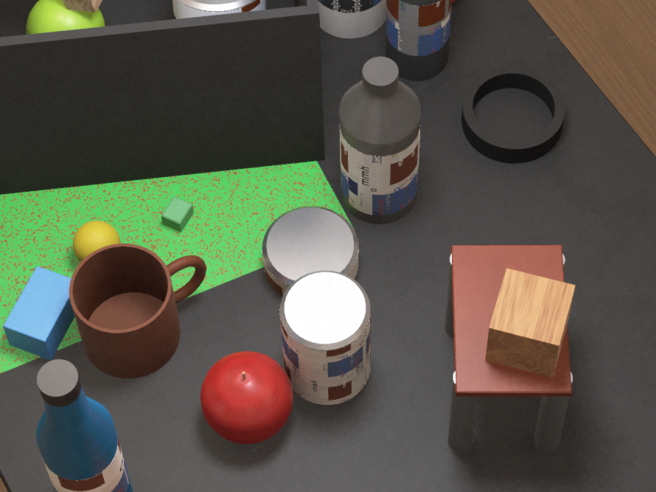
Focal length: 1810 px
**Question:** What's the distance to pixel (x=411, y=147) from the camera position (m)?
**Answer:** 1.56 m.

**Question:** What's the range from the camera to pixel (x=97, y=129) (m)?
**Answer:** 1.6 m.

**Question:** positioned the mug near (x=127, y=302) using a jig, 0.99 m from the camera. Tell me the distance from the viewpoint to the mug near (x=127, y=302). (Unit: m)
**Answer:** 0.99 m.

